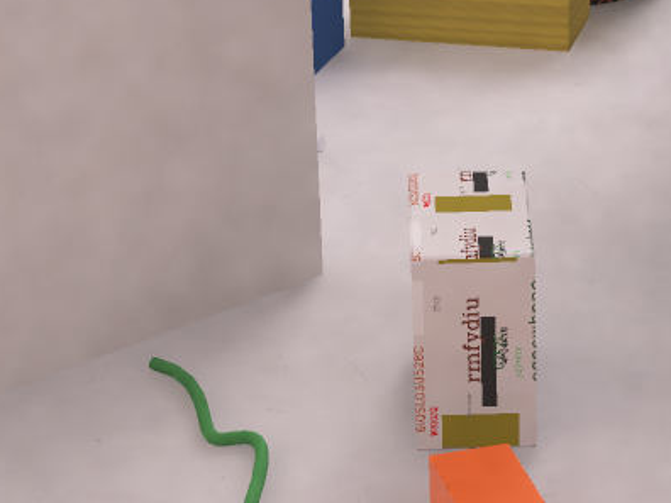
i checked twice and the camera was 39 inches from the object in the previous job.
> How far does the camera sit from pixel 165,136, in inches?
38.2
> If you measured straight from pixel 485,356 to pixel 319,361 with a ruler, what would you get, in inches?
3.5
